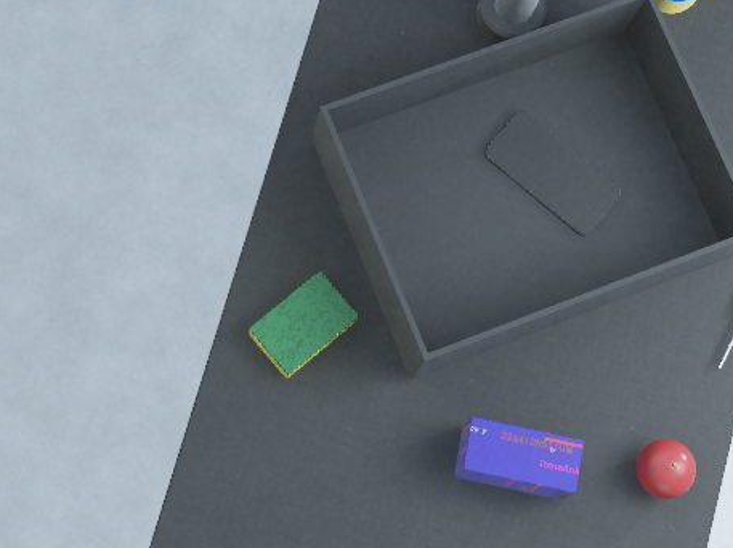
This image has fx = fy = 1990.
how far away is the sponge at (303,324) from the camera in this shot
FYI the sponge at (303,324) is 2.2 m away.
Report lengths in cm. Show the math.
Distance = 220.0 cm (from the question)
No estimate is needed, so the answer is 220.0 cm.
